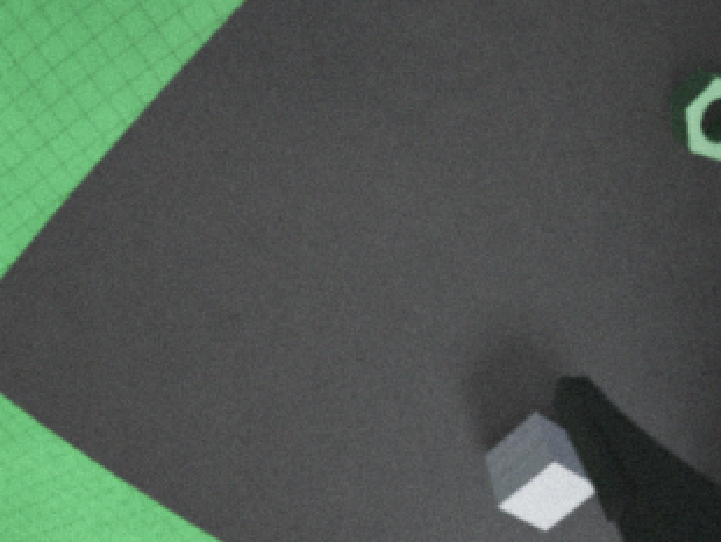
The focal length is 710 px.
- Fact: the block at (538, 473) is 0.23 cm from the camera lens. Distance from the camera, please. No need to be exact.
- 0.23 cm can't be right. It looks like about 26 cm.
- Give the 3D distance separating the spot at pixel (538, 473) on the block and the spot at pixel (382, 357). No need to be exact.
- I get 8 cm.
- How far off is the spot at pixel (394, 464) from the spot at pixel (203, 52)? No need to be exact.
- 18 cm or so.
